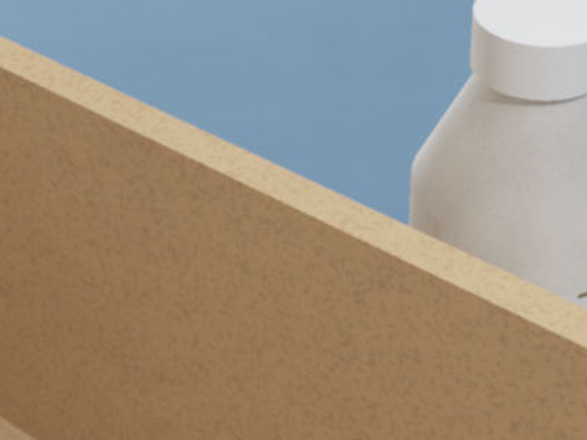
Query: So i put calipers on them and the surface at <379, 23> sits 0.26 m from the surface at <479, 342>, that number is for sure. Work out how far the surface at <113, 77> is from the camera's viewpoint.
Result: The camera is 0.473 m from the surface at <113, 77>.
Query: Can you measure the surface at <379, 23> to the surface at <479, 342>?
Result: I get 0.26 m.
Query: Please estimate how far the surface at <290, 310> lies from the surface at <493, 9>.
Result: It comes to 0.059 m.
